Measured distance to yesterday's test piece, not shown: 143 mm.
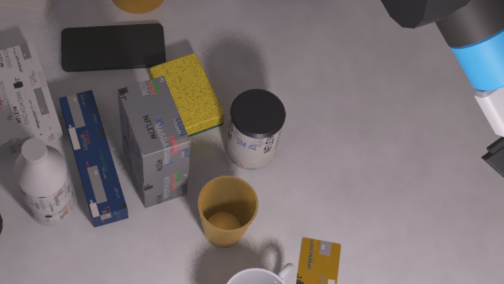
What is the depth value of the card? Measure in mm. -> 1145 mm
